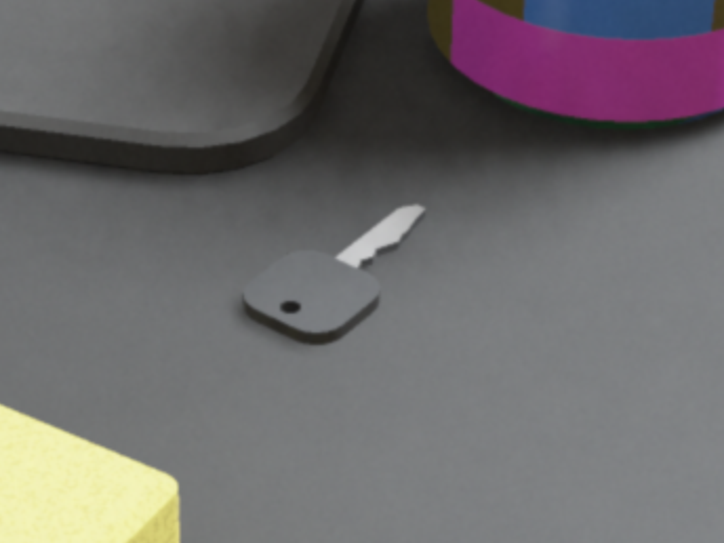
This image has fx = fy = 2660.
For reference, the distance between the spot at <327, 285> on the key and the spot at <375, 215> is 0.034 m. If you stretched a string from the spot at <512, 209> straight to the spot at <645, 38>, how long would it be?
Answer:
I get 0.052 m.
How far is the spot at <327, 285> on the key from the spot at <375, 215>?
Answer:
I get 0.034 m.
